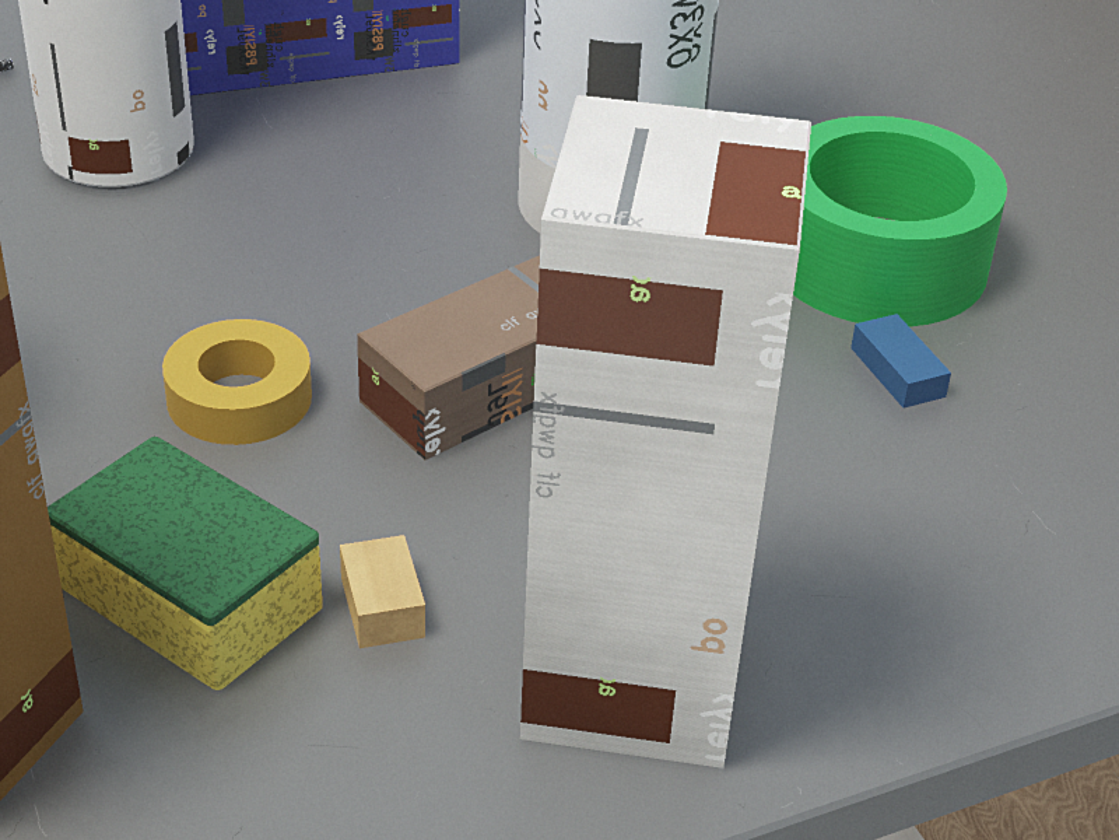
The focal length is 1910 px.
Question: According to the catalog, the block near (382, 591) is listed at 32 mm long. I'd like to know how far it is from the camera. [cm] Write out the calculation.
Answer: Real size ≈ 3.2 cm (as stated)
Endpoints: (374, 540), (391, 641)
Size in the image = √((391 - 374)² + (641 - 540)²) = 102 px
Depth = focal length × real size / size in the image = 1910 × 3.2 / 102 = 59.9 cm
